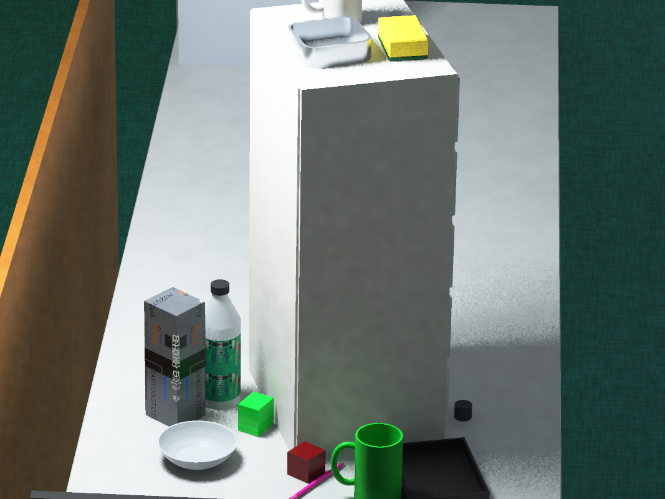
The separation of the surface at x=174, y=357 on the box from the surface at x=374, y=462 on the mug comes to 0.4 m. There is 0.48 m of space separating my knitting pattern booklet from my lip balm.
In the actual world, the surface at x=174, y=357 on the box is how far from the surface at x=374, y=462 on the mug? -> 0.4 m
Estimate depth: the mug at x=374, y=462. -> 5.2 m
